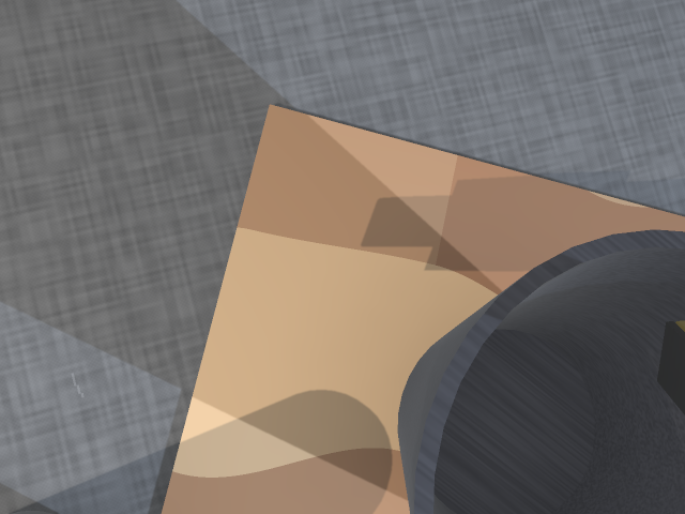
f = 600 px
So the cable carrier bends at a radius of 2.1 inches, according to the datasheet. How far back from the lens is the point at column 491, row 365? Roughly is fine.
About 7 inches.
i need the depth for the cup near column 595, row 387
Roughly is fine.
Looks like 7 inches.
